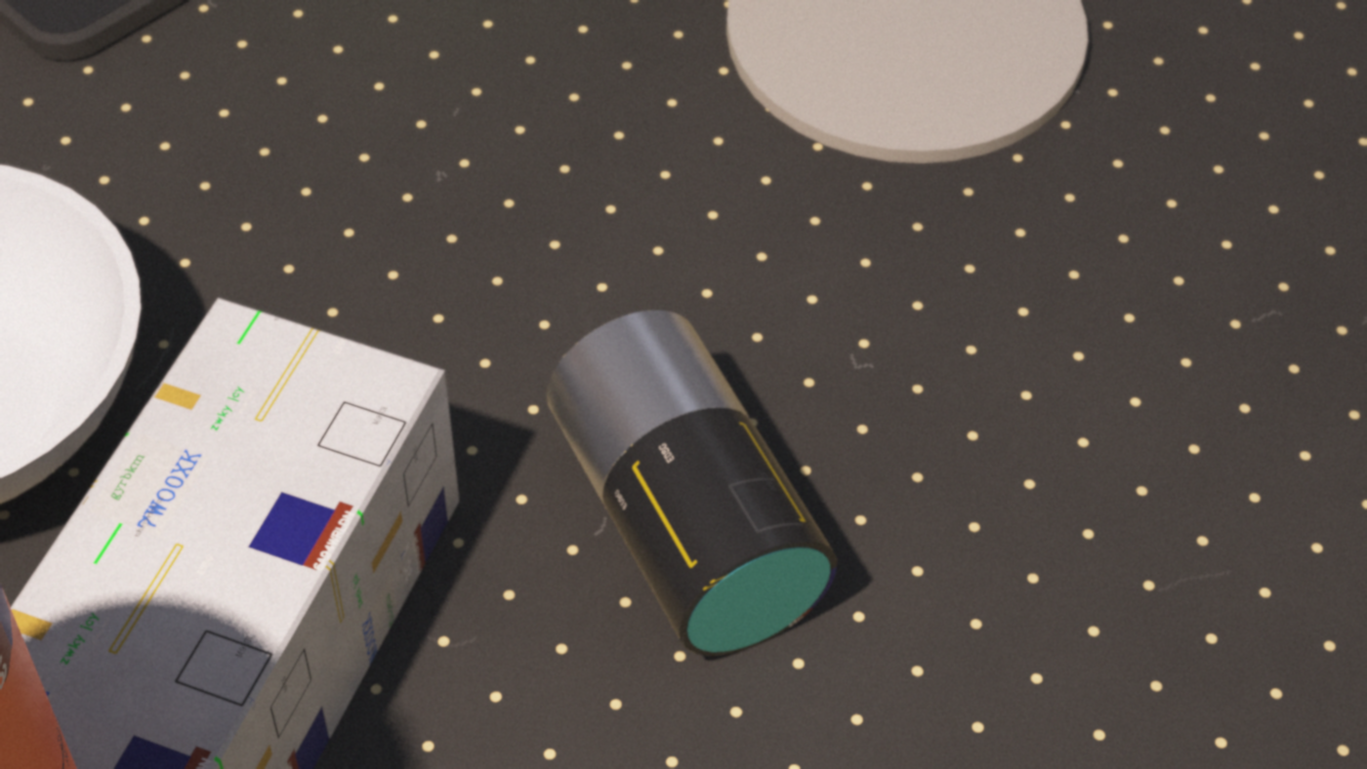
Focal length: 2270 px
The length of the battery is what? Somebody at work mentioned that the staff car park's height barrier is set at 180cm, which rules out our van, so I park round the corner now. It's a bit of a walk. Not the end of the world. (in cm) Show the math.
Distance from the camera ≈ 43.6 cm
Opposite edges: (602, 326), (778, 633)
Size in the image = √((778 − 602)² + (633 − 326)²) = 354 px
Real size = distance from the camera × size in the image / focal length = 43.6 × 354 / 2270 = 6.8 cm
